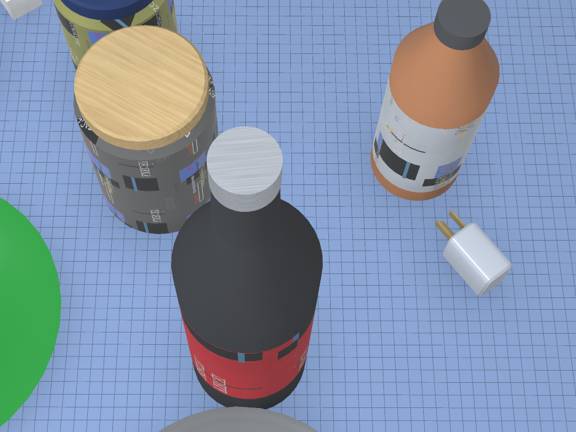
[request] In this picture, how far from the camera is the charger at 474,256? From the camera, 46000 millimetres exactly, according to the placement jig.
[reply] I think there's been a mix-up: it looks like 662 millimetres, not 46000 millimetres.
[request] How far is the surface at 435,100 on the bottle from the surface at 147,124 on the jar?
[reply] roughly 171 millimetres
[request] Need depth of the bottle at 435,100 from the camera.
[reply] roughly 589 millimetres
